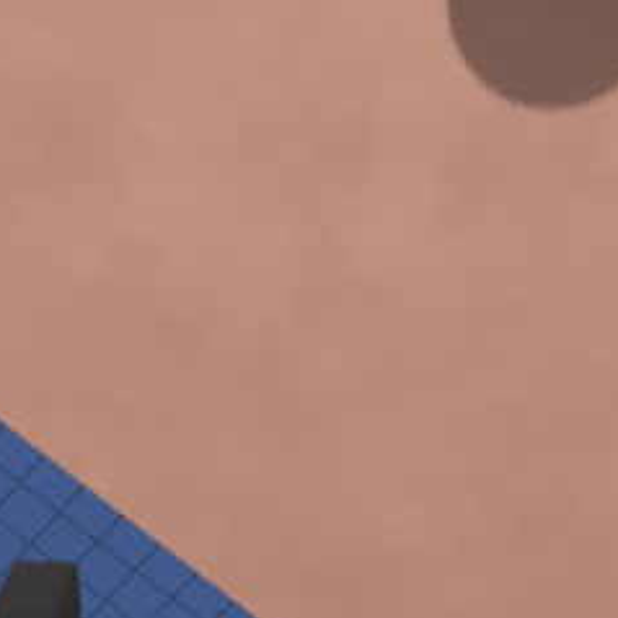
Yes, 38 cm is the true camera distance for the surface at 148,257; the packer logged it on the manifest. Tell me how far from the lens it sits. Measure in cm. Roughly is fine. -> 38
